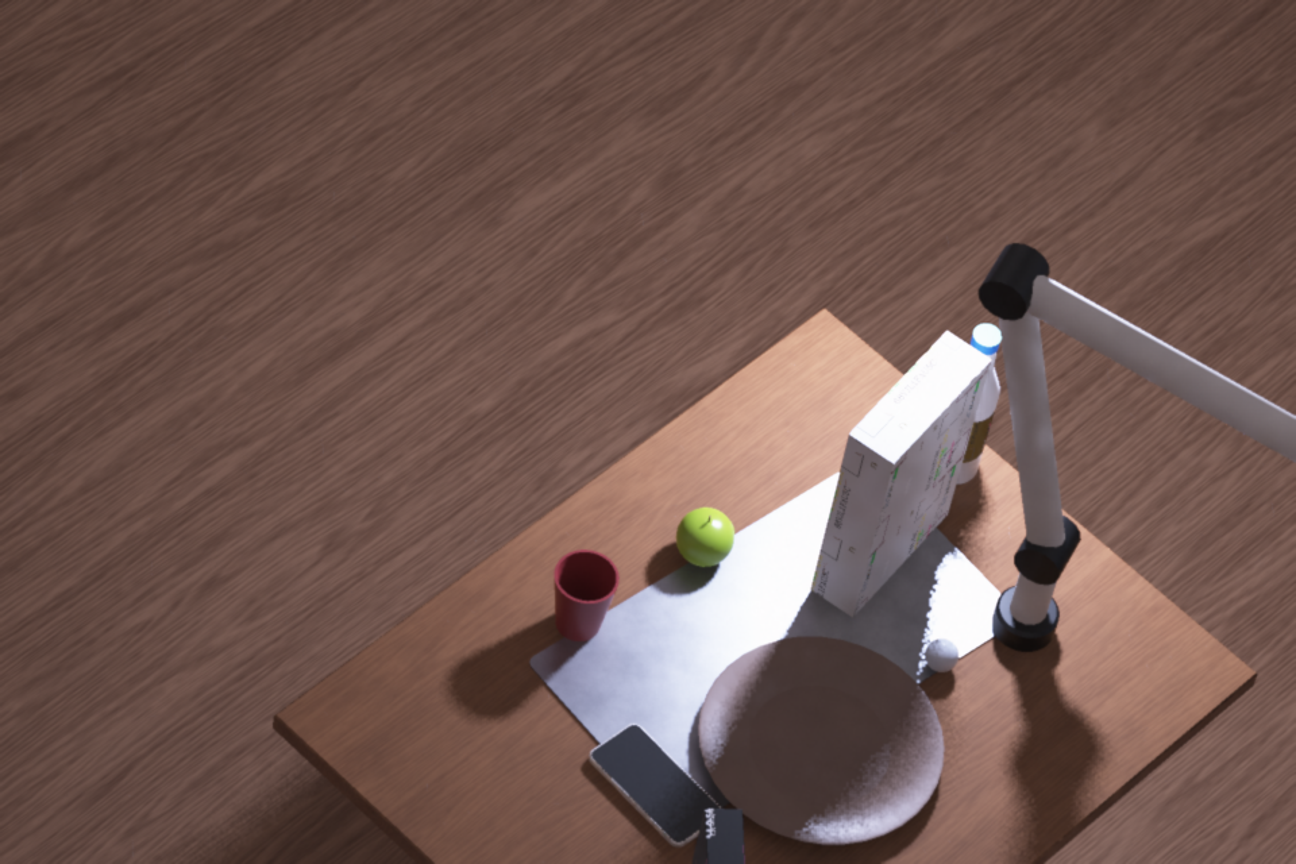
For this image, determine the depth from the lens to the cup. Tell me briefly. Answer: The z-distance from the camera to the cup is 5.37m.
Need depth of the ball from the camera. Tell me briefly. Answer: In camera coordinates, the ball has a depth of 5.37m.
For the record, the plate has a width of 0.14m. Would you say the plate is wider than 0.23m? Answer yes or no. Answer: No
